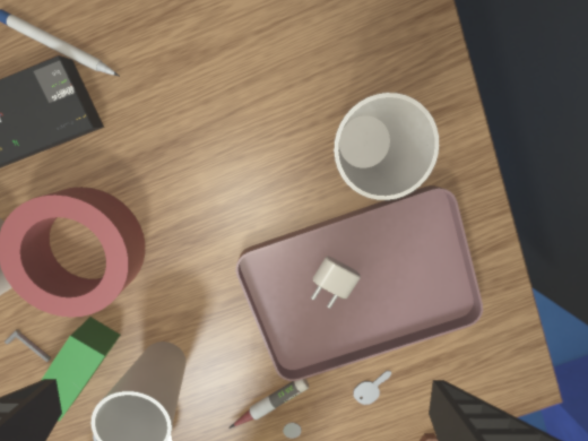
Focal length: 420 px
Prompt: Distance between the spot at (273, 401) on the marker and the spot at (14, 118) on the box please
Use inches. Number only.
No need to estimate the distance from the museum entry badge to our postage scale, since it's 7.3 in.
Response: 14.6

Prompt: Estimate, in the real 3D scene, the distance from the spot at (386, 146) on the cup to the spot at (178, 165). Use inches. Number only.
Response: 7.9

